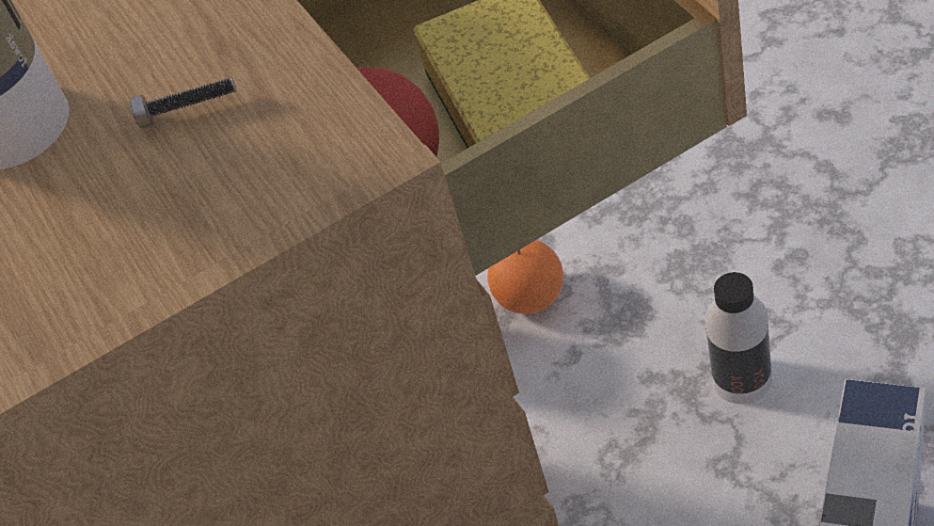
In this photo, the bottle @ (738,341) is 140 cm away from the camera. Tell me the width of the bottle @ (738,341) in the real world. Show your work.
Depth = 140.0 cm (your figure)
Edge pixels: (707, 341), (769, 335)
Size in pixels = √((769 − 707)² + (341 − 335)²) = 62 px
Focal length ≈ 1570 px
True size = depth × size in pixels ÷ focal length = 140.0 × 62 ÷ 1570 = 5.5 cm
